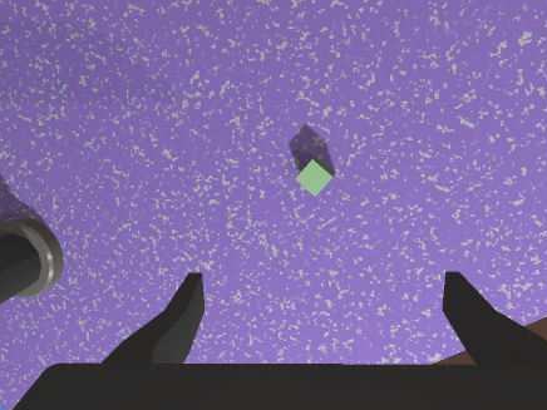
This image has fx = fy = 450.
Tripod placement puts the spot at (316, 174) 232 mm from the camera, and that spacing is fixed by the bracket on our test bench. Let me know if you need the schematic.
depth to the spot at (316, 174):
232 mm
